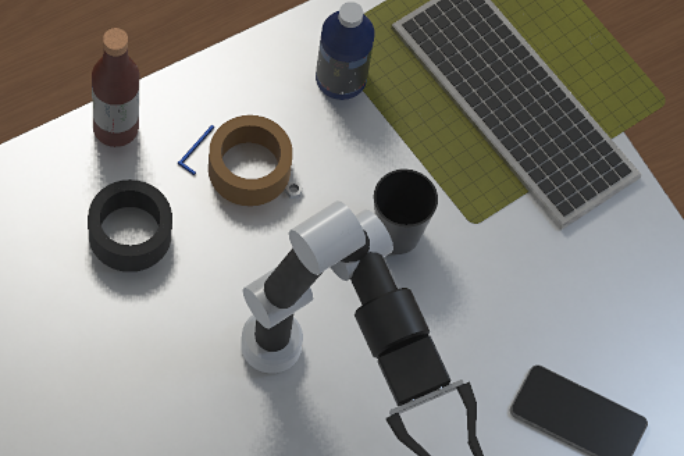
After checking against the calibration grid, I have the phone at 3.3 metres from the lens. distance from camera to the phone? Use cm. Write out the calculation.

Distance from the camera = 330.0 cm, as given
There's nothing to calculate: the depth is 330.0 cm.
